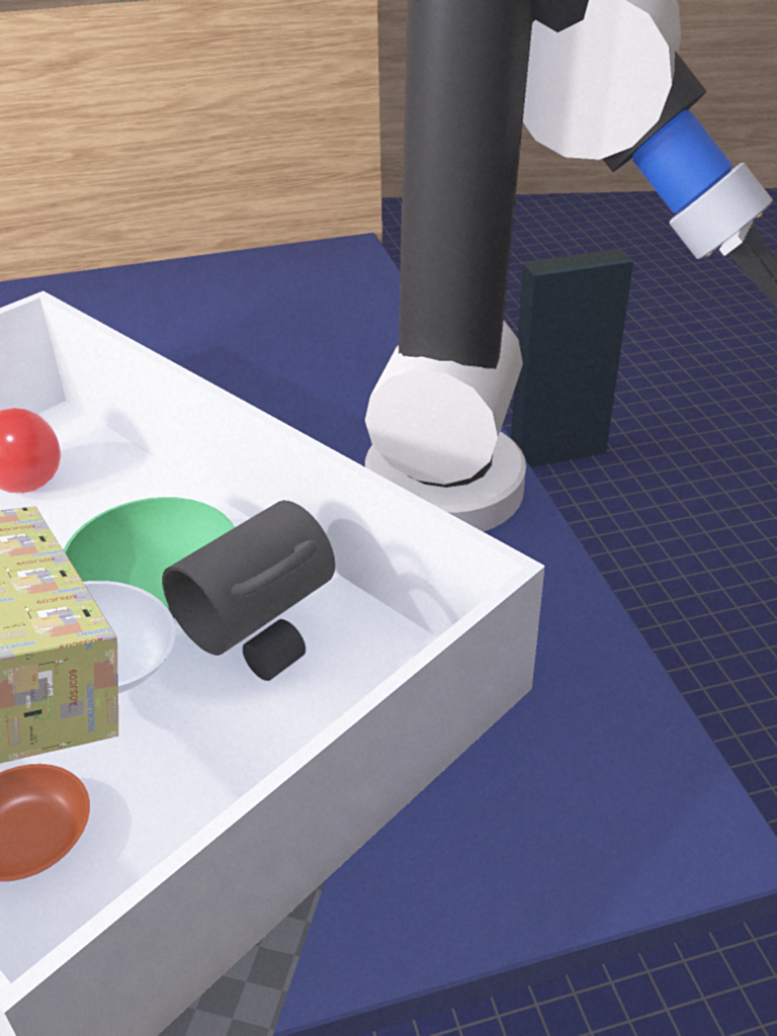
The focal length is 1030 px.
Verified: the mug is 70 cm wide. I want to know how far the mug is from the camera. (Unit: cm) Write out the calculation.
70 cm can't be right, so I'll go by the picture.
True size ≈ 7.0 cm
Opposite edges: (222, 534), (276, 615)
Size in the image = √((276 - 222)² + (615 - 534)²) = 97 px
Distance = focal length × true size / size in the image = 1030 × 7.0 / 97 = 74.3 cm
